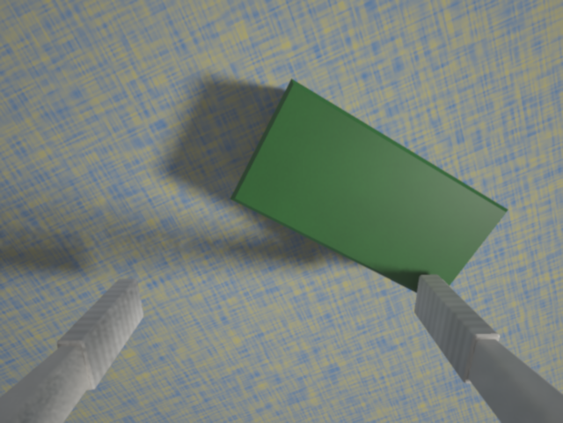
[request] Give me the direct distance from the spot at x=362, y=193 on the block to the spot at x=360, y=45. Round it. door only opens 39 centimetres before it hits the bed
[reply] around 6 centimetres
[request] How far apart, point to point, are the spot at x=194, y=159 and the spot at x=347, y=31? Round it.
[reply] around 8 centimetres
